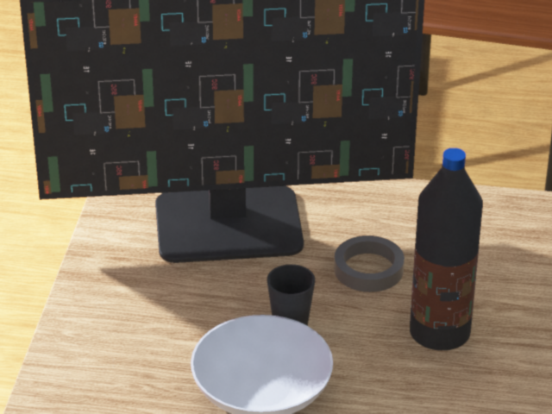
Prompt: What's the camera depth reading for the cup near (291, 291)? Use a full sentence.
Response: The cup near (291, 291) sits 8.2 feet from the camera.

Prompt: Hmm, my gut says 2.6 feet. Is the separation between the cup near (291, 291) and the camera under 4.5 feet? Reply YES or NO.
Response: NO.

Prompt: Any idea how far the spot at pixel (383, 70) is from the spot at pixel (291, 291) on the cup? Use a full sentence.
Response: The distance from the spot at pixel (291, 291) on the cup to the spot at pixel (383, 70) is 1.1 feet.

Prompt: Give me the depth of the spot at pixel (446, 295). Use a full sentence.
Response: The spot at pixel (446, 295) is at a depth of 7.9 feet.

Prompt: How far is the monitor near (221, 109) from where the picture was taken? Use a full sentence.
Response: The monitor near (221, 109) is at a depth of 8.3 feet.

